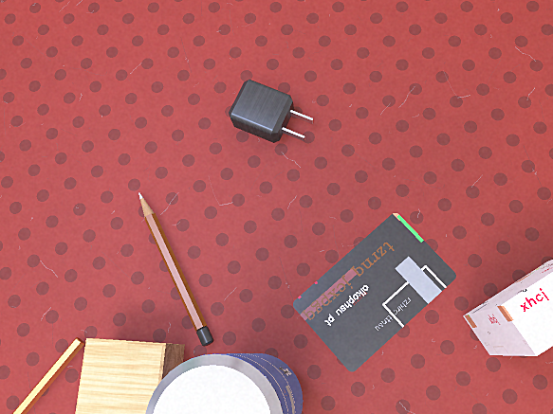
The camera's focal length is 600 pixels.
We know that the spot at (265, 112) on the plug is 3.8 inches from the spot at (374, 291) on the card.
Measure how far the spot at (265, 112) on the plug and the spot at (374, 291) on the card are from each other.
3.8 inches

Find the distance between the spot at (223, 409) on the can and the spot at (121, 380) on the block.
3.4 inches

